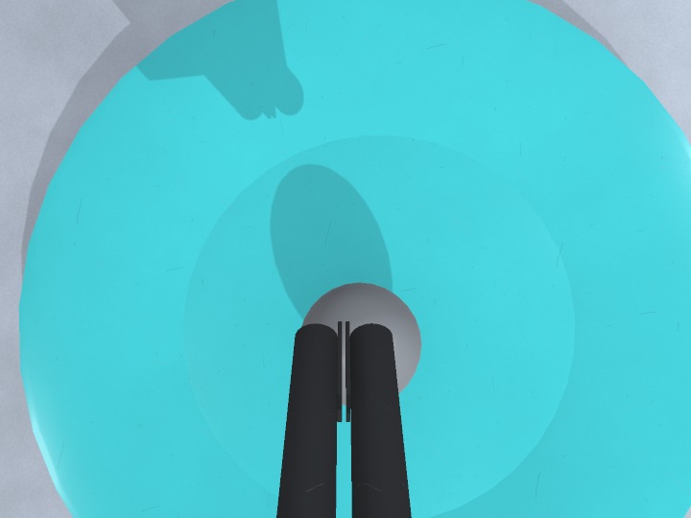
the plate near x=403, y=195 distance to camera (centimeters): 18.8
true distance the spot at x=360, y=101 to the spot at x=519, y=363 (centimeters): 12
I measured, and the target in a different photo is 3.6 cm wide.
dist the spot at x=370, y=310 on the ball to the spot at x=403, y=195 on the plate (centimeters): 5.7
